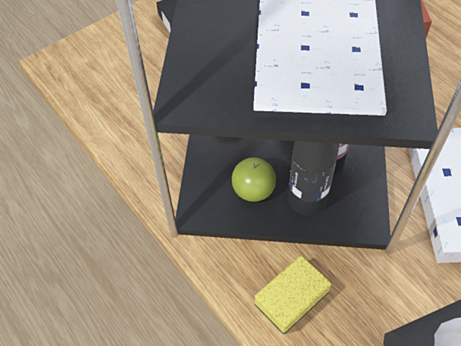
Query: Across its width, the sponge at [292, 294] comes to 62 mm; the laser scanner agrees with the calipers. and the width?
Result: 62 mm
